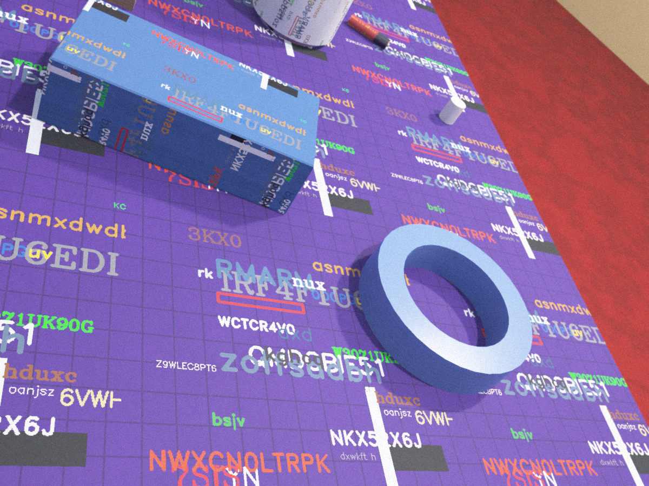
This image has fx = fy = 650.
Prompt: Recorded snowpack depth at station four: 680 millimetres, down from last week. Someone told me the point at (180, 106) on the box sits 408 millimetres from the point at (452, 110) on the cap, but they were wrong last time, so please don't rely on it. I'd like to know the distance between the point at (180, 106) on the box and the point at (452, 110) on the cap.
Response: roughly 296 millimetres

